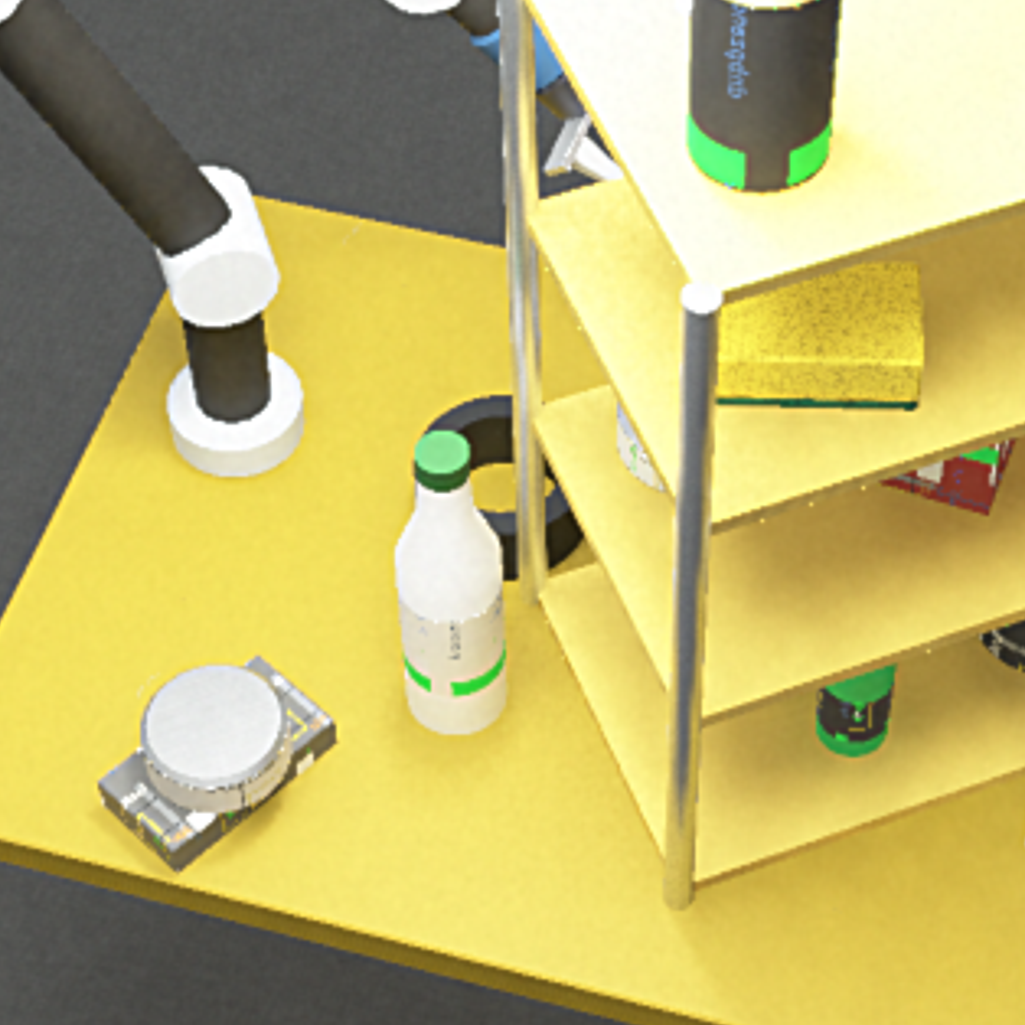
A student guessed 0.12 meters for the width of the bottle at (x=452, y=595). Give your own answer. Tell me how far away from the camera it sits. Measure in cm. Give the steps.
Real size ≈ 5.7 cm
Edges: (400, 585), (501, 580)
Size in pixels = √((501 − 400)² + (585 − 580)²) = 101 px
Focal length ≈ 3010 px
Depth = focal length × real size ÷ size in pixels = 3010 × 5.7 ÷ 101 = 169.9 cm
